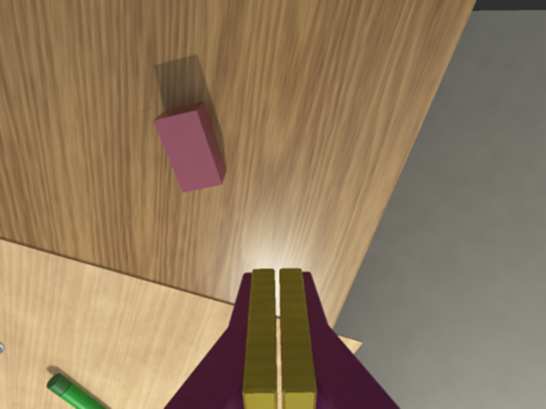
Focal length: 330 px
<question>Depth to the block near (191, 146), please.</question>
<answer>about 17 centimeters</answer>
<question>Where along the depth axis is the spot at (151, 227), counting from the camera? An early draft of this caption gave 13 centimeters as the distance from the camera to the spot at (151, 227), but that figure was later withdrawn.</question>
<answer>about 21.8 centimeters</answer>
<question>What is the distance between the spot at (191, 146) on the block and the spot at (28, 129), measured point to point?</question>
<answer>about 9.8 centimeters</answer>
